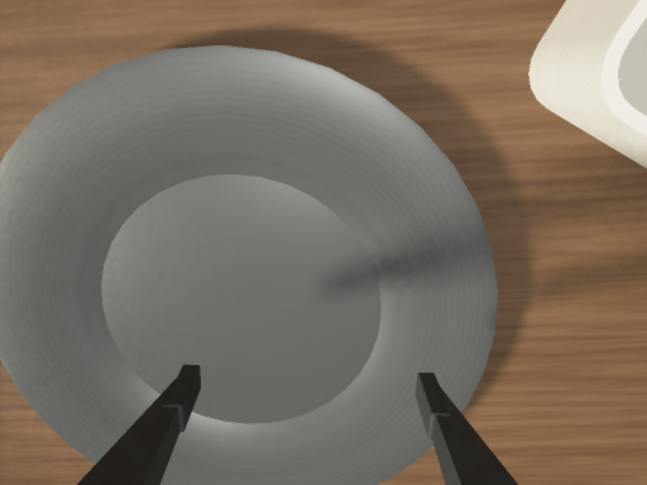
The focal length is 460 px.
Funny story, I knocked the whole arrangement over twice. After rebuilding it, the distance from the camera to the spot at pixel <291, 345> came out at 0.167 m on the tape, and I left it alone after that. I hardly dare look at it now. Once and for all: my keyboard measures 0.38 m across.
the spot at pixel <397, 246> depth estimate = 0.148 m
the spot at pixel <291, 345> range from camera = 0.167 m
